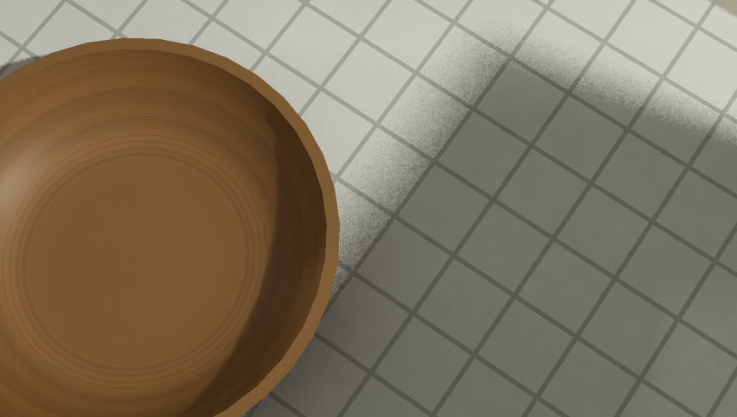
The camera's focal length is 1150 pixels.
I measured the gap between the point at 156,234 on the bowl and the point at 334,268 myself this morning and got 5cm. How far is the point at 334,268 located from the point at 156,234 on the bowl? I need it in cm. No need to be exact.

5cm

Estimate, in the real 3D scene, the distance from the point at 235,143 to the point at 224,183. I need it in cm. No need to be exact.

1cm

